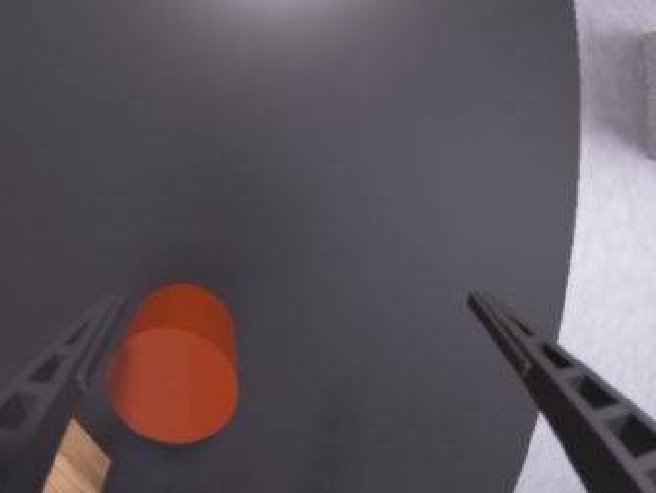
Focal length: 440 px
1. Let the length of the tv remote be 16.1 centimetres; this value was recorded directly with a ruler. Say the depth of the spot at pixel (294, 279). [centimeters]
~20.8 centimetres
